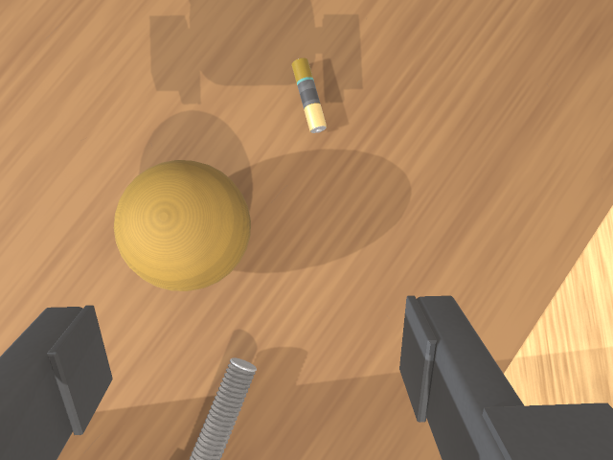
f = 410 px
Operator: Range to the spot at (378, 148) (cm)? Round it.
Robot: 25 cm
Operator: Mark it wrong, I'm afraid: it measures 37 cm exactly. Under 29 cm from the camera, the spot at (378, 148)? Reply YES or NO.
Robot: NO
